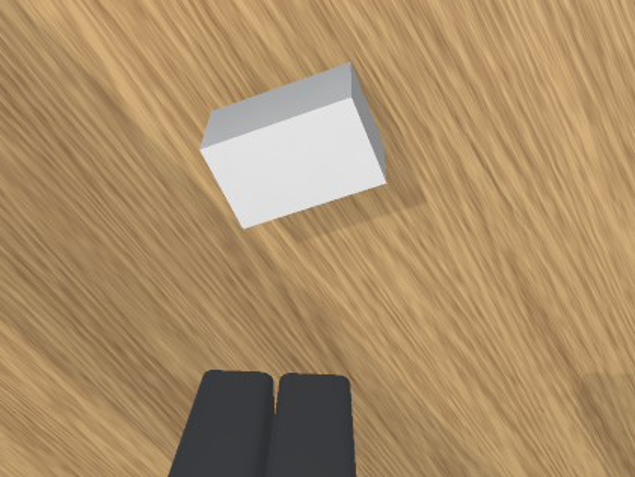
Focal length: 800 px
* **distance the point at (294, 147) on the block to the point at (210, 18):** 5.1 cm
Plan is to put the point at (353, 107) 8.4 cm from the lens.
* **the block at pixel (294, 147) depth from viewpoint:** 25.9 cm
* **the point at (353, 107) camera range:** 25 cm
